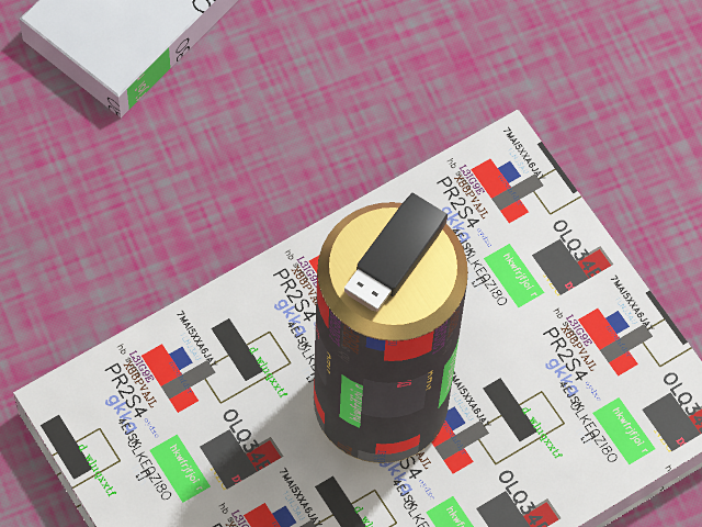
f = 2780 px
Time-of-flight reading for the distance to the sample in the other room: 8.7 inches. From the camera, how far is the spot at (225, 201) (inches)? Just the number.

45.6

